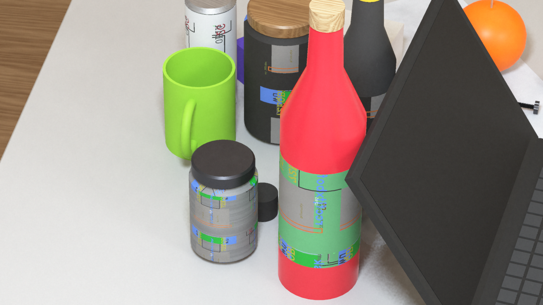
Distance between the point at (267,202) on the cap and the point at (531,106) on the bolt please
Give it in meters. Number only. 0.33
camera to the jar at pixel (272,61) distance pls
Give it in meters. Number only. 1.7
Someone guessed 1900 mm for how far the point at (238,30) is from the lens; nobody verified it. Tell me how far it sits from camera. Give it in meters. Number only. 1.94
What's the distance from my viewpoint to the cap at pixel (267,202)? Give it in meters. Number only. 1.66
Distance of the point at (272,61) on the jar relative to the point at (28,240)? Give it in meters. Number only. 0.3
